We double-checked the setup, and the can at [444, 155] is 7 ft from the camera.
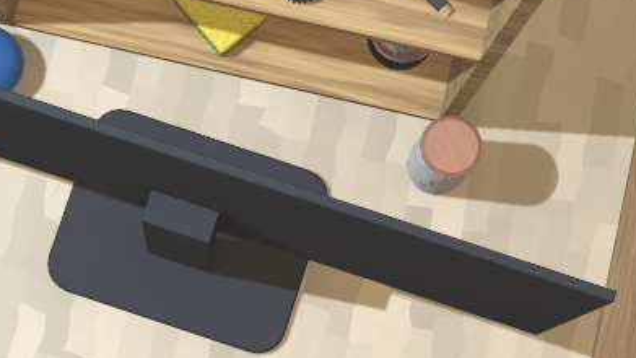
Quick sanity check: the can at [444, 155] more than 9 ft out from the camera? no
